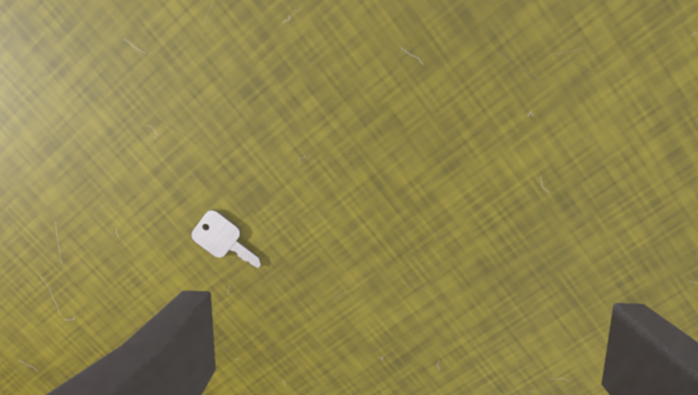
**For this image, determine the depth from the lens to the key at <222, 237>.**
0.247 m

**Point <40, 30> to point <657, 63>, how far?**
0.294 m

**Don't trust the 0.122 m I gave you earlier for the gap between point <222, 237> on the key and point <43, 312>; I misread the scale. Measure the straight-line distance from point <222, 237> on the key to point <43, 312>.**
0.12 m

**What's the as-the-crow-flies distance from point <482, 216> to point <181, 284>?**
0.167 m

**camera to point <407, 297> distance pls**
0.253 m

